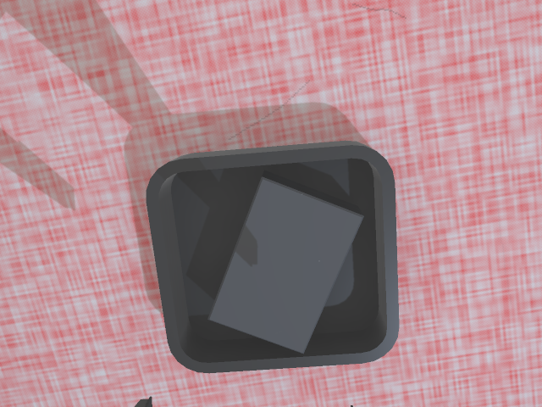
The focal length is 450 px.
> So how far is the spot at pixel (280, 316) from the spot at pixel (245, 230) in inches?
Somewhere around 1.7 inches.
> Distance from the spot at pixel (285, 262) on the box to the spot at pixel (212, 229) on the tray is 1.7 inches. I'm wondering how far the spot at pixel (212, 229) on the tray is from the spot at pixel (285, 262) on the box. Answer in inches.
The answer is 1.7 inches.
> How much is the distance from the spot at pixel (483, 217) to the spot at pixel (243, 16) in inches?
5.8 inches
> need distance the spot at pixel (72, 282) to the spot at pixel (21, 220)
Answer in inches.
I get 1.6 inches.
